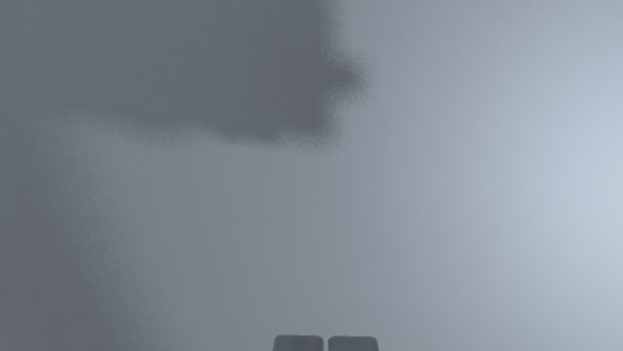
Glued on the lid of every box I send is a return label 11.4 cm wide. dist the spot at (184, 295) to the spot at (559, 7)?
16.8 cm
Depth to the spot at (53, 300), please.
22.9 cm
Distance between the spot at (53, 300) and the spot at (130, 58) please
11.3 cm
